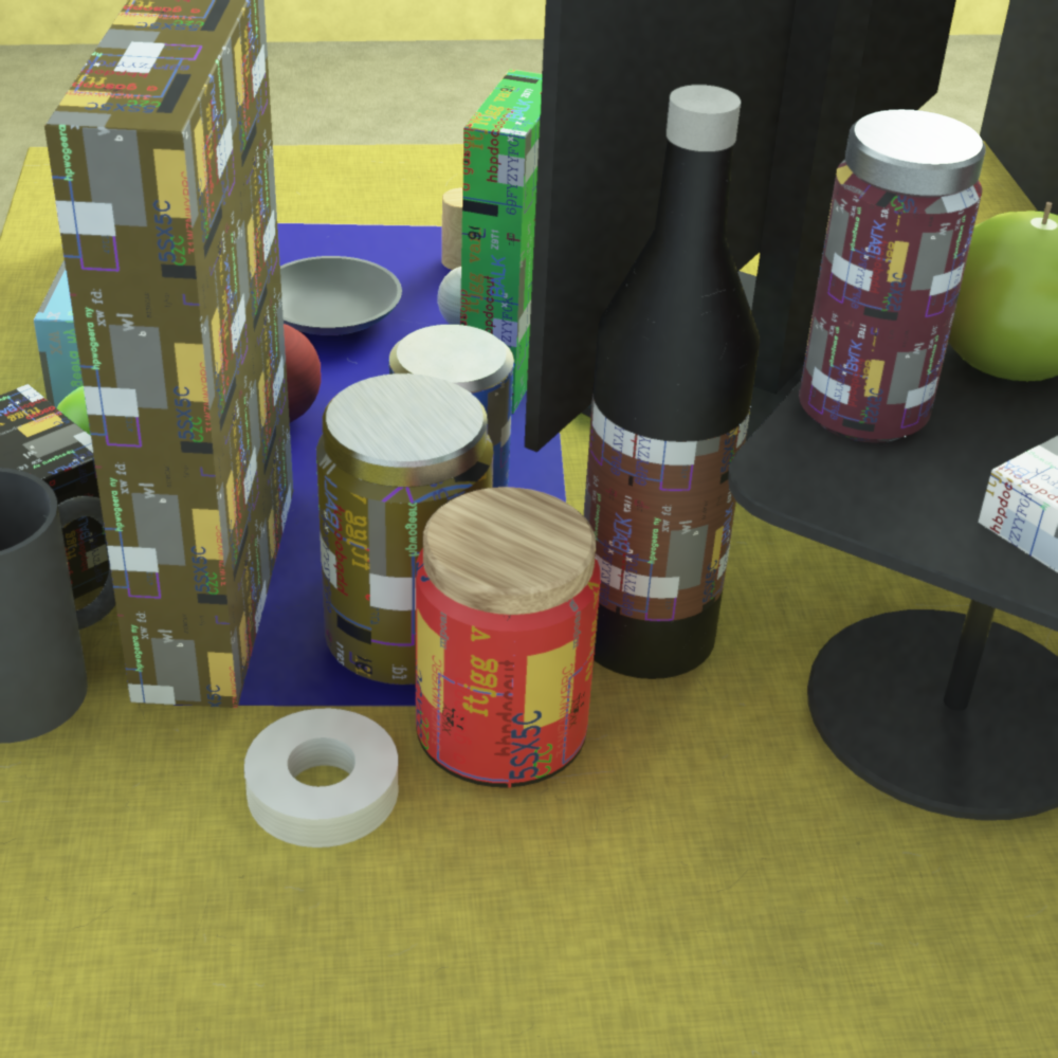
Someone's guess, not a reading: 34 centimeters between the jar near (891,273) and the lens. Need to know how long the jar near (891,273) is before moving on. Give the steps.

Distance from the camera ≈ 70.3 cm
Endpoints: (864, 441), (921, 112)
Span in the image = sqrt((921 - 864)^2 + (441 - 112)^2) = 334 px
Focal length ≈ 1620 px
Real span = distance from the camera * span in the image / focal length = 70.3 * 334 / 1620 = 14.5 cm
